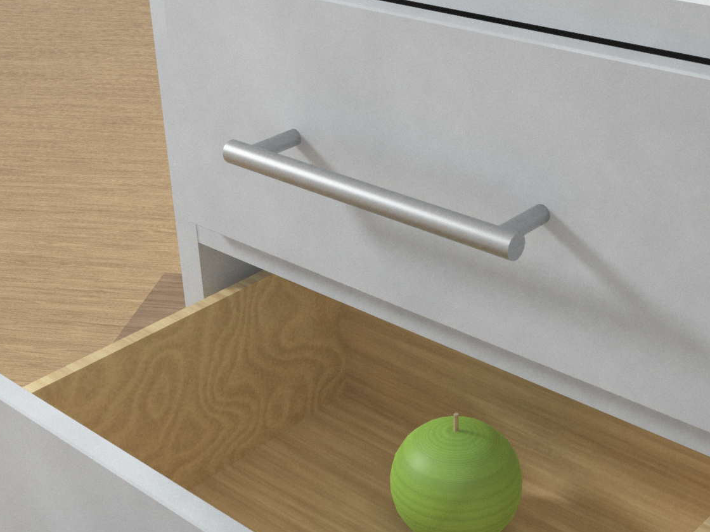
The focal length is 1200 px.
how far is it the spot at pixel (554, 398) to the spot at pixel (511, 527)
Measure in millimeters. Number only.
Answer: 73
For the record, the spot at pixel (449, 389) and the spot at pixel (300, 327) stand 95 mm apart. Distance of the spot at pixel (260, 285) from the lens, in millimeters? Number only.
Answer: 677
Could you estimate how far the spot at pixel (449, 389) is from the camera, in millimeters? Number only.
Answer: 696
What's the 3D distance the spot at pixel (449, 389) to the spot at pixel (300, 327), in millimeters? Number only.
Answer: 95
